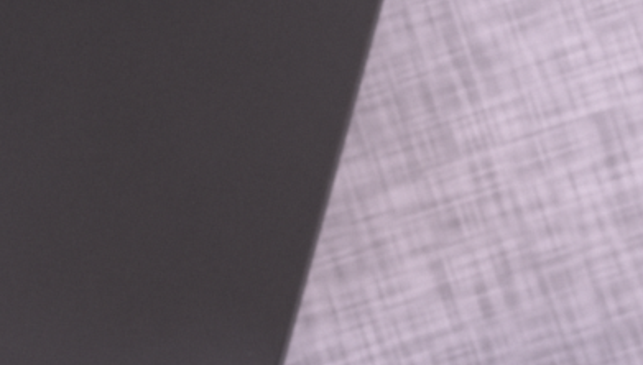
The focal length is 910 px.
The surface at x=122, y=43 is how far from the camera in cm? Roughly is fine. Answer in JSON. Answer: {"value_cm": 21}
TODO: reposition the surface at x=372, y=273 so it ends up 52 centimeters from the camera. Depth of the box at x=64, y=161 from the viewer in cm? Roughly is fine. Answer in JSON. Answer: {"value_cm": 21}
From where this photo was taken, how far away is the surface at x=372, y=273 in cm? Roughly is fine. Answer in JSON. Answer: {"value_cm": 25}
